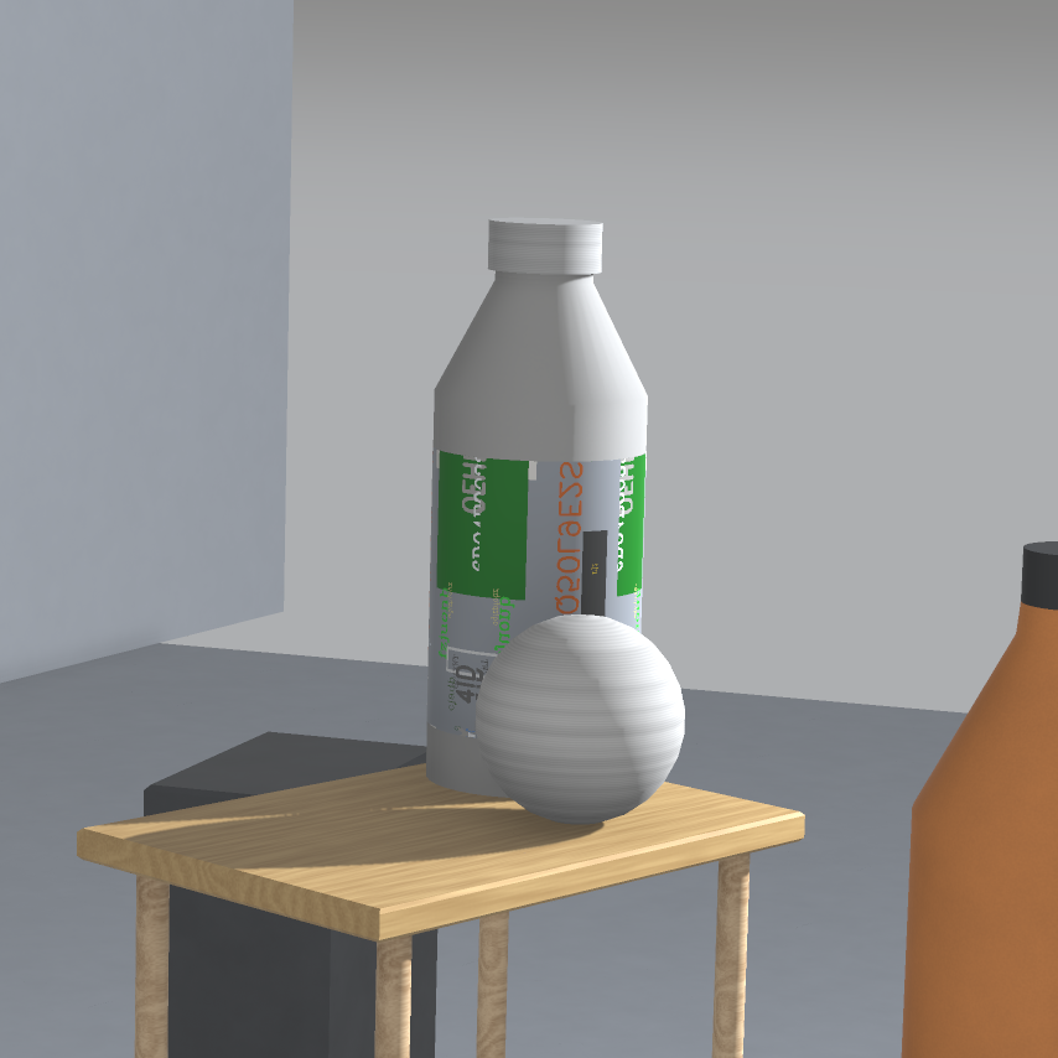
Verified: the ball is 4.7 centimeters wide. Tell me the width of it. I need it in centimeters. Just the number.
4.7
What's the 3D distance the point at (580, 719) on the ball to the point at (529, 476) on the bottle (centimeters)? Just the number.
6.8
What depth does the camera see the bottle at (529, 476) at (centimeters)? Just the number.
79.9
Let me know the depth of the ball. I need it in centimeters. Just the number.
76.1
